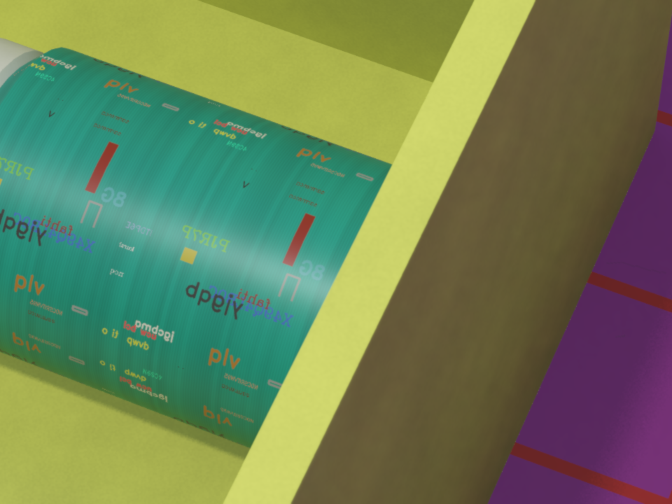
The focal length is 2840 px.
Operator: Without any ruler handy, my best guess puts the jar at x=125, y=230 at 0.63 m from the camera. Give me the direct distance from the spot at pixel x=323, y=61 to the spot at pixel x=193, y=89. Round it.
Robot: about 0.04 m
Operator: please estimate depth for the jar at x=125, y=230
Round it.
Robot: about 0.71 m
